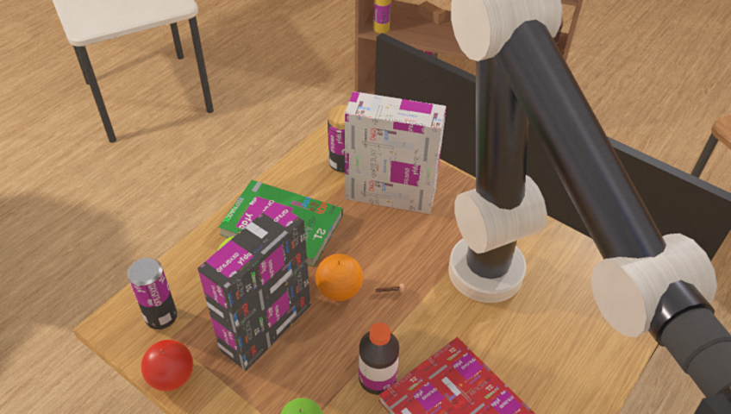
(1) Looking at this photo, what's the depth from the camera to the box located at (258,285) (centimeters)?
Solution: I'd estimate 102.5cm.
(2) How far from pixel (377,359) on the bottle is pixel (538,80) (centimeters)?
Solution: Roughly 44.9cm in a straight line.
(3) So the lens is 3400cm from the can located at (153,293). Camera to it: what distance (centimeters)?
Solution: That 3400cm doesn't fit this picture. I'd estimate 109.9cm.
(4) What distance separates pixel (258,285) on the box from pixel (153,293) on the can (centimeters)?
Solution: Around 19cm, point to point.
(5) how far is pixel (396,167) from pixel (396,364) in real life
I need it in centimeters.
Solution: That's roughly 37.2cm.
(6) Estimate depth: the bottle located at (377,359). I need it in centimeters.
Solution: 103.3cm, roughly.
